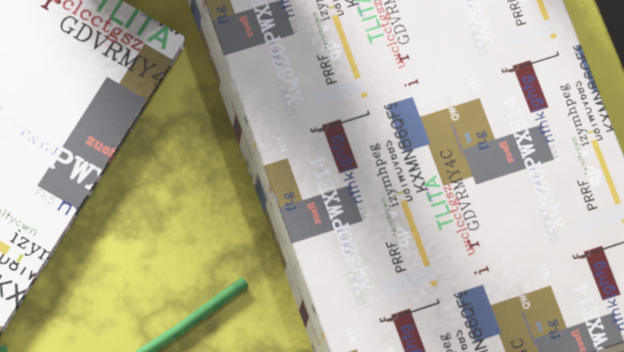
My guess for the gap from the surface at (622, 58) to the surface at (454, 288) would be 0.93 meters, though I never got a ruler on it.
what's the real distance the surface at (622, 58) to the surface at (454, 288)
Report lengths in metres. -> 0.91
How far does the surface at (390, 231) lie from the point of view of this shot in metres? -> 1.6
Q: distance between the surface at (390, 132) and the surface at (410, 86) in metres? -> 0.03
